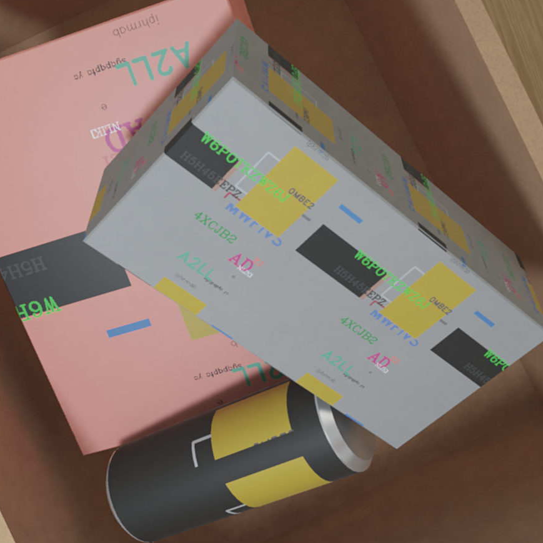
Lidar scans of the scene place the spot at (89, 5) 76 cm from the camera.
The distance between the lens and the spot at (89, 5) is 76 cm.
